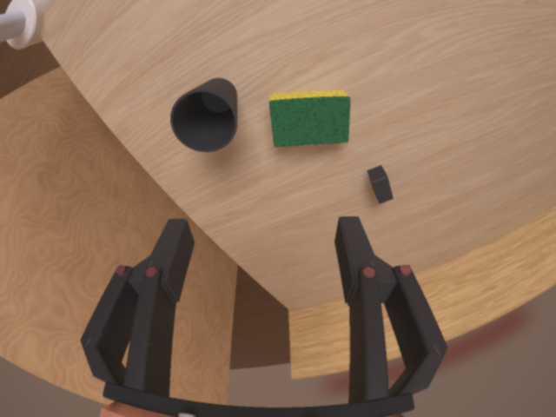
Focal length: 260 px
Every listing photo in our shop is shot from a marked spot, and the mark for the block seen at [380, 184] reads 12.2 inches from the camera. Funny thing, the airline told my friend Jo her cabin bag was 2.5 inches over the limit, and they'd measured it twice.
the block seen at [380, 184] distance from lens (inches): 12.2
